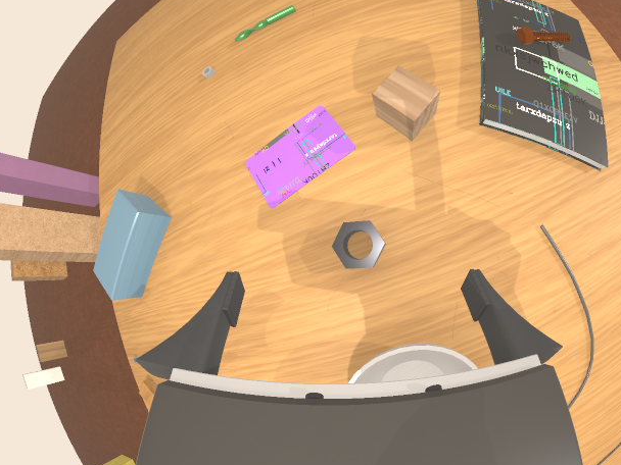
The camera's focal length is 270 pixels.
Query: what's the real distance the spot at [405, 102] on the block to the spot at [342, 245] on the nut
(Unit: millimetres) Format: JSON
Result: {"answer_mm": 108}
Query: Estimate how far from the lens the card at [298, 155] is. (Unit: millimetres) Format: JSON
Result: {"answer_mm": 216}
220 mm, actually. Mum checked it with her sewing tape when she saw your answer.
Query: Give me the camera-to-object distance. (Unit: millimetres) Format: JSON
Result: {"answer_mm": 220}
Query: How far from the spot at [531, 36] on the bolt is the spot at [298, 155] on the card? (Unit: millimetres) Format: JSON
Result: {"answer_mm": 250}
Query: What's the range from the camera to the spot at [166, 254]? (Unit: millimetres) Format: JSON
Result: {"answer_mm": 263}
